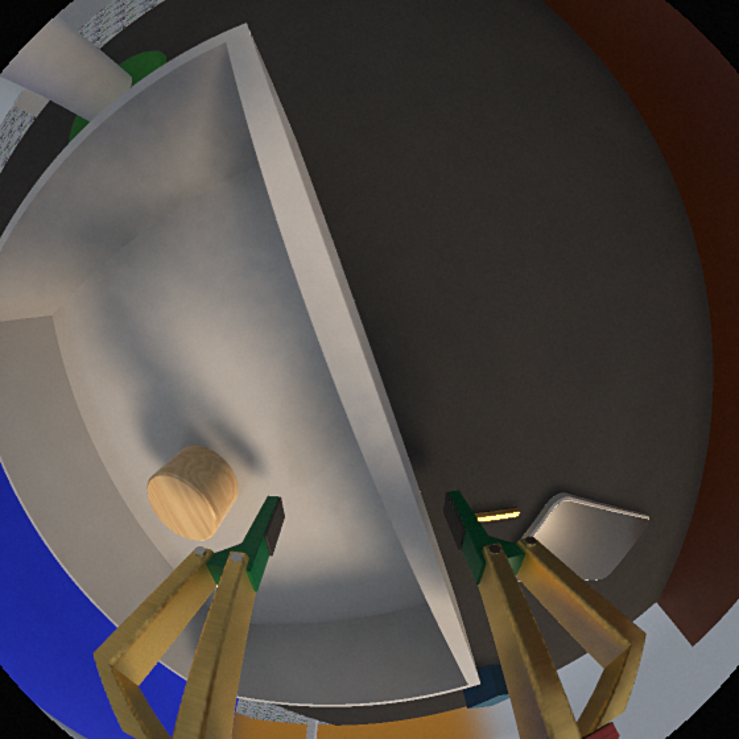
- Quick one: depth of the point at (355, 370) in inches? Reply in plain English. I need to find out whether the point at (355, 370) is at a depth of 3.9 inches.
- The depth is 2.1 inches.
